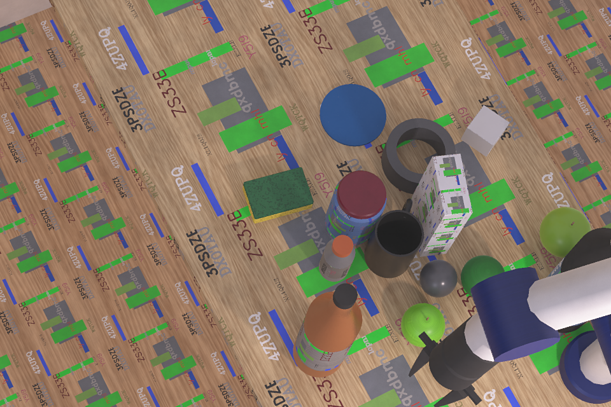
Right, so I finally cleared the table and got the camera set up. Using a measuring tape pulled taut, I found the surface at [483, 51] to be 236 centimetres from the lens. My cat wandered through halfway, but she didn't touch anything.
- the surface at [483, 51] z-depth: 236 centimetres
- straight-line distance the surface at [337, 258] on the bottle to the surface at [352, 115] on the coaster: 28 centimetres
